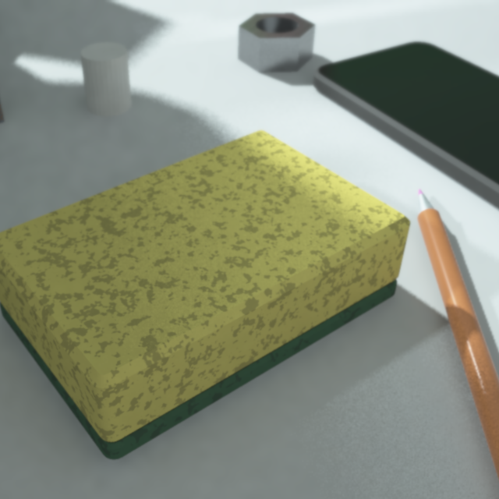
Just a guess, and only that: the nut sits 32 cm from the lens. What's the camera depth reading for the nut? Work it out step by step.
Actual span ≈ 3.6 cm
Edge pixels: (238, 42), (313, 42)
Span in the image = 313 - 238 = 75 px
Focal length ≈ 700 px
Distance from the camera = focal length × actual span / span in the image = 700 × 3.6 / 75 = 33.6 cm
